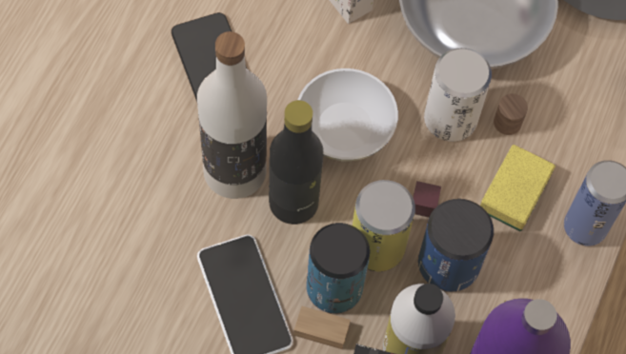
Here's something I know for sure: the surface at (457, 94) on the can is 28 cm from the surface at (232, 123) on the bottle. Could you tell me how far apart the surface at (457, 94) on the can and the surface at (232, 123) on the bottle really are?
Straight line: 28 cm.
